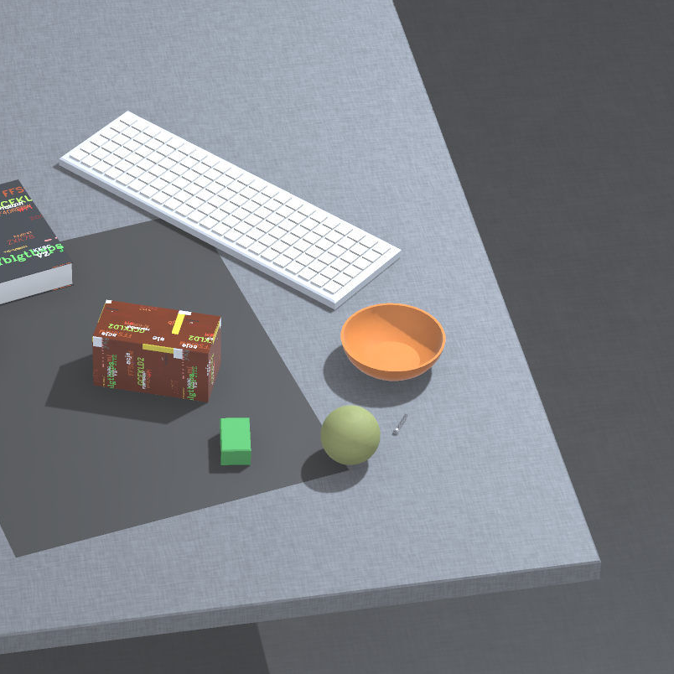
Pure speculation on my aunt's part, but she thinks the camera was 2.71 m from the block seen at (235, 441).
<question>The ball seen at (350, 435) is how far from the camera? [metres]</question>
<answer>3.53 m</answer>
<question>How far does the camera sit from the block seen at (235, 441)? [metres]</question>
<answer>3.57 m</answer>
